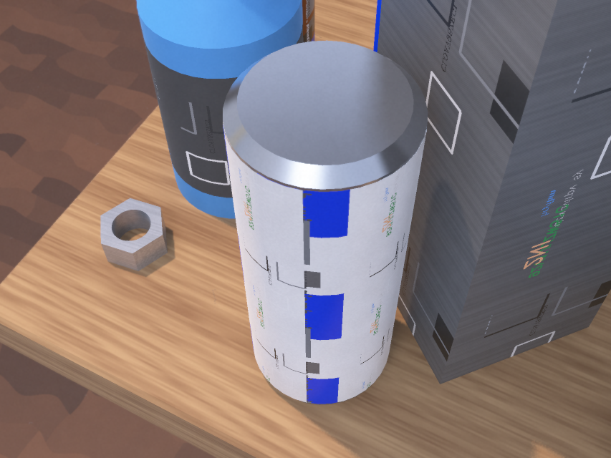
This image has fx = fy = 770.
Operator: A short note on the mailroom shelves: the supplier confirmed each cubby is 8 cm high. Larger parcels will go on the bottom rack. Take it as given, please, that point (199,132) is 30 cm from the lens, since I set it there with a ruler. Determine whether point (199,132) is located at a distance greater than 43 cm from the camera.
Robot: no
